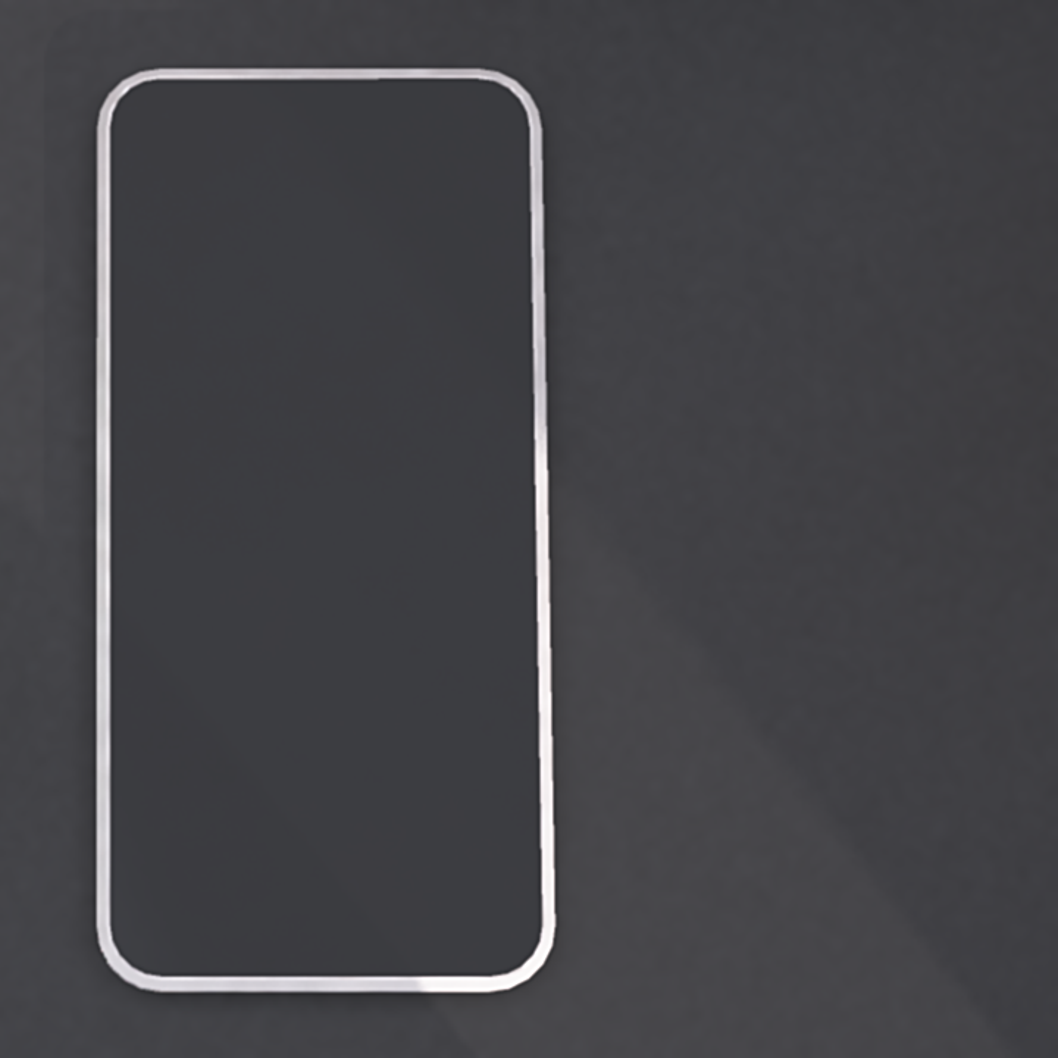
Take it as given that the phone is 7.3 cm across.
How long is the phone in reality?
15.1 cm
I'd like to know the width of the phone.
7.3 cm
